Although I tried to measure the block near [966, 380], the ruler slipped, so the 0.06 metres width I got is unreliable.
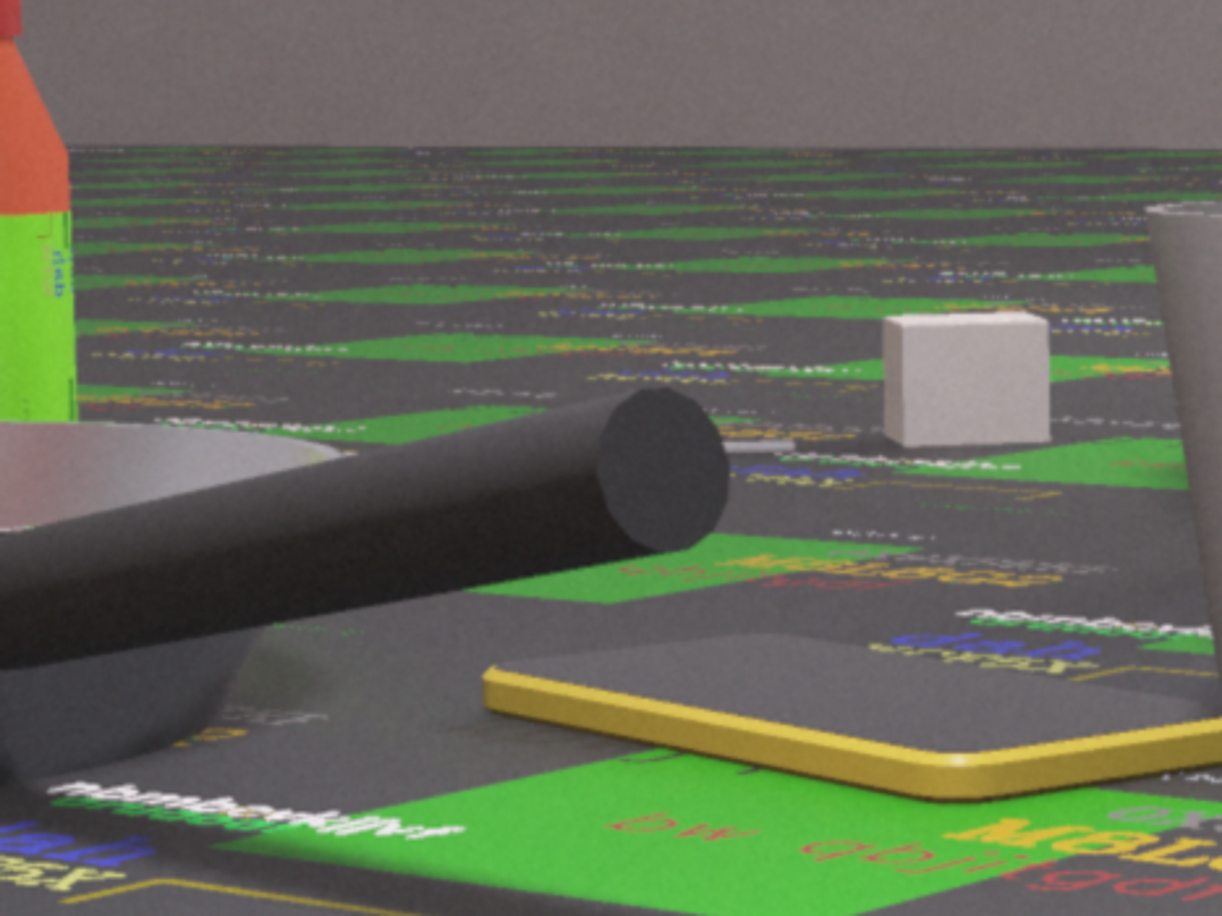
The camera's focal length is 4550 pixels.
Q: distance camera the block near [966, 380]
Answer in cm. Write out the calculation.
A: True size: about 4.7 cm
Edges: (886, 382), (1049, 377)
Size in the image = sqrt((1049 - 886)^2 + (382 - 377)^2) = 163 px
Depth = focal length * true size / size in the image = 4550 * 4.7 / 163 = 131.2 cm
